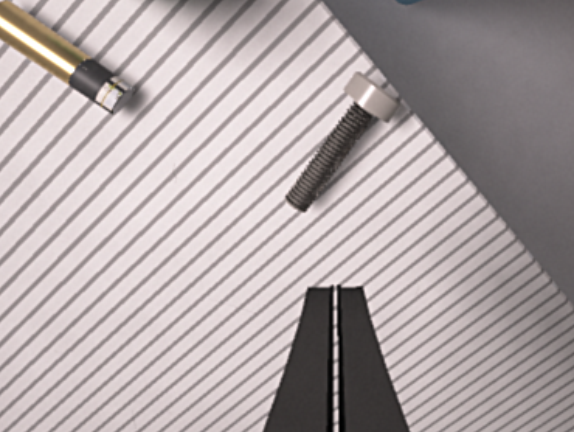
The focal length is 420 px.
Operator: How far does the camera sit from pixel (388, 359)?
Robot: 301 millimeters
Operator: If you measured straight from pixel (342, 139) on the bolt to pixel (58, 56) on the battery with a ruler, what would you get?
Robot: 144 millimeters
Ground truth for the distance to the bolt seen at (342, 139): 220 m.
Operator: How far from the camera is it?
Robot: That 220 m doesn't fit this picture. I'd estimate 220 millimeters.
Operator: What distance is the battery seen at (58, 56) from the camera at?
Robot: 218 millimeters
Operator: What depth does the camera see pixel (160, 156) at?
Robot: 253 millimeters
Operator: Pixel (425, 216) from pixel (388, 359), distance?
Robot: 115 millimeters
